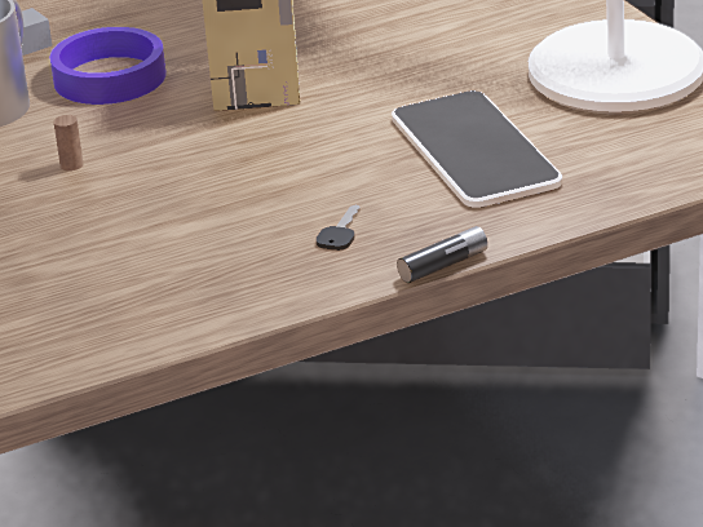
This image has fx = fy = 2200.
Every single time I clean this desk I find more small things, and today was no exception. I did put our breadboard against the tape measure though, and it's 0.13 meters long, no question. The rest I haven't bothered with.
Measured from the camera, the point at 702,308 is 2.67 meters away.
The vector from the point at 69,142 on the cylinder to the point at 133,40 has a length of 0.19 meters.
